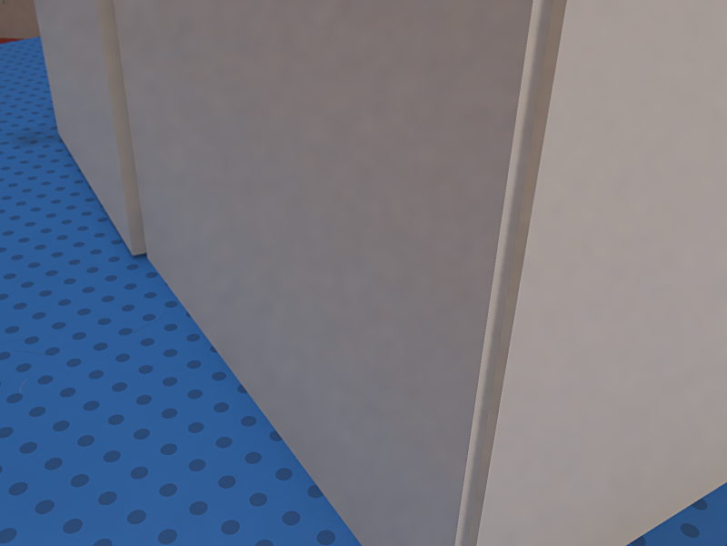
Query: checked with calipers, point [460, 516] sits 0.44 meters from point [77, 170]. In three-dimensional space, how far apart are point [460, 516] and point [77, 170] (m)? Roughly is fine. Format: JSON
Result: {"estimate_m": 0.44}
